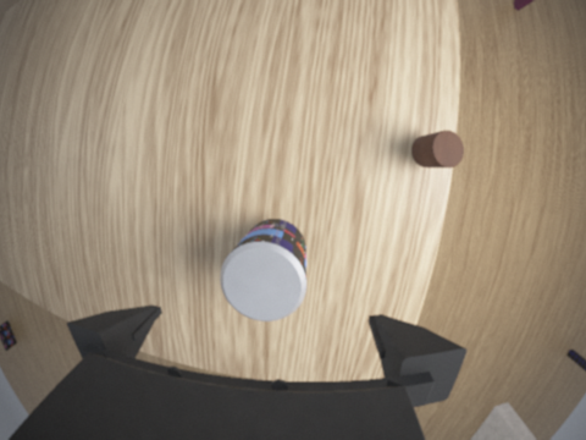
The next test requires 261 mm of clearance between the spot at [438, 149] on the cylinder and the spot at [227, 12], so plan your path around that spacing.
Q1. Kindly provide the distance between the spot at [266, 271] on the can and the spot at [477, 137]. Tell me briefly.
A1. I'd say 1302 mm.

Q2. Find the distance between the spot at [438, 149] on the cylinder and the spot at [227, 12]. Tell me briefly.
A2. About 312 mm.

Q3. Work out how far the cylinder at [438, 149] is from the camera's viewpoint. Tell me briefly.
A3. That's 232 mm.

